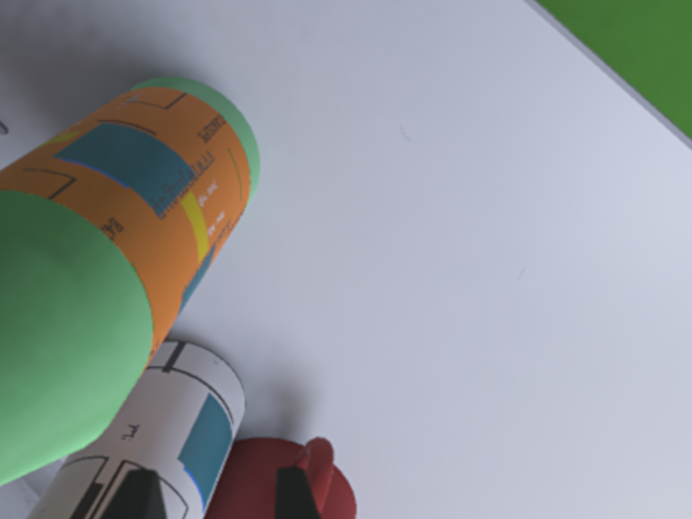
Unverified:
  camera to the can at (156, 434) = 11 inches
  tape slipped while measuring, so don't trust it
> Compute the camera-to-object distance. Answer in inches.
9.6 inches
